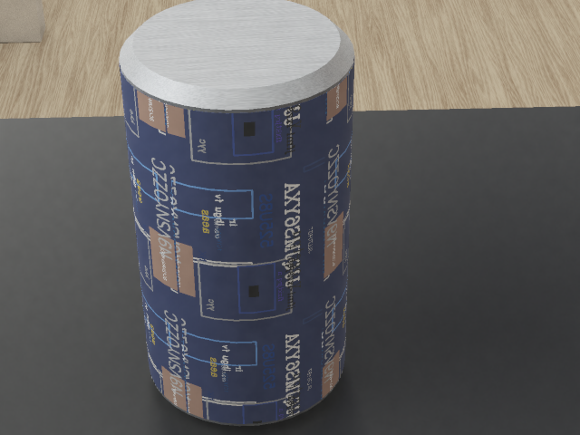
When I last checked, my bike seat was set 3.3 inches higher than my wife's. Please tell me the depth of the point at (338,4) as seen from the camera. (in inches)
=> 82.6 inches
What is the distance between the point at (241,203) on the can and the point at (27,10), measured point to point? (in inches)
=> 67.4 inches
